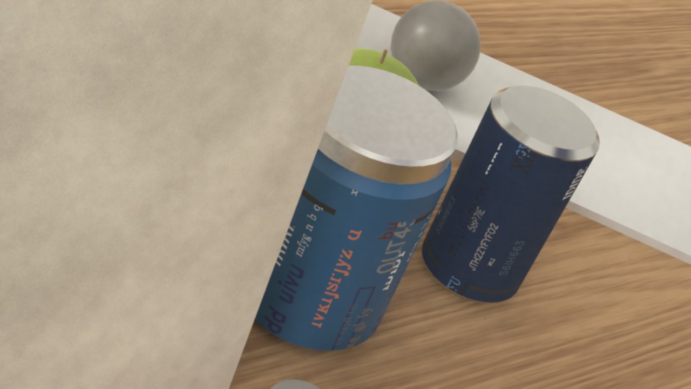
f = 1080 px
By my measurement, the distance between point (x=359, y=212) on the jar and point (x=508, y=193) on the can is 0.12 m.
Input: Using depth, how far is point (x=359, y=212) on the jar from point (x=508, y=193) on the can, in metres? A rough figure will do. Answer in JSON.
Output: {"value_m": 0.12}
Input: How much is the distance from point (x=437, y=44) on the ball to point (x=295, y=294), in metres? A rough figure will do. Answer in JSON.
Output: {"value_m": 0.28}
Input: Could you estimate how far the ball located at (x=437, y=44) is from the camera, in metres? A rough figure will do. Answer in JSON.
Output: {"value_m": 0.78}
